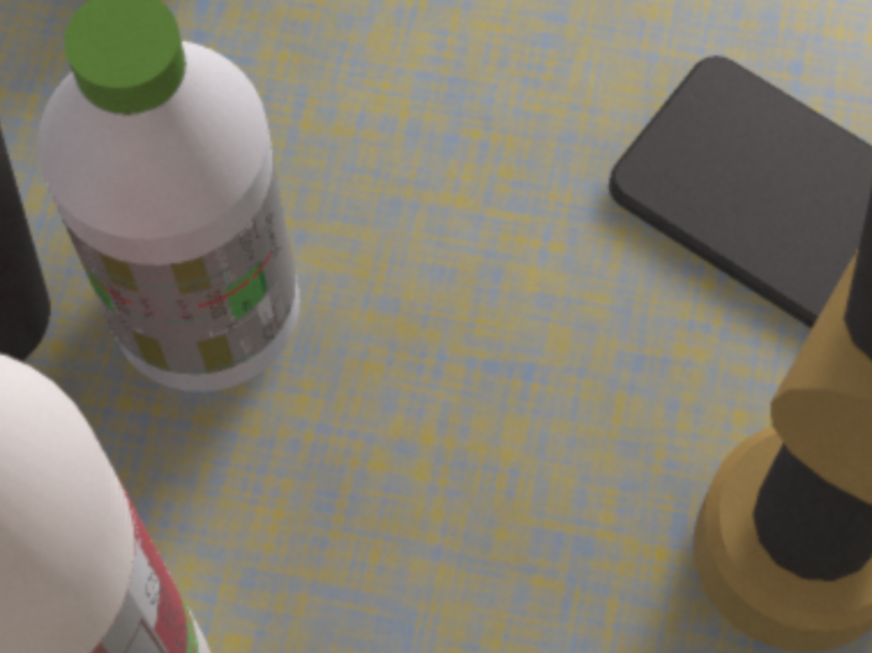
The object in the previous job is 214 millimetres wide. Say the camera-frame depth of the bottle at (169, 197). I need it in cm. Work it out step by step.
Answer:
Actual size: about 6.3 cm
Opposite edges: (70, 233), (271, 144)
Apparent size = sqrt((271 - 70)^2 + (233 - 144)^2) = 220 px
Focal length: about 1700 px
Depth = focal length * actual size / apparent size = 1700 * 6.3 / 220 = 48.7 cm
